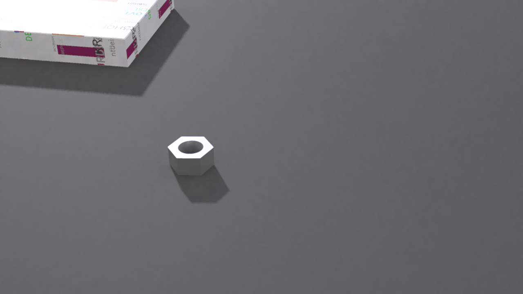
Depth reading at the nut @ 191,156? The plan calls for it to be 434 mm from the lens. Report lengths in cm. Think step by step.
True span ≈ 2.9 cm
Edges: (168, 156), (213, 156)
Span in pixels = 213 - 168 = 45 px
Focal length ≈ 740 px
Distance from the camera = focal length * true span / span in pixels = 740 * 2.9 / 45 = 47.7 cm
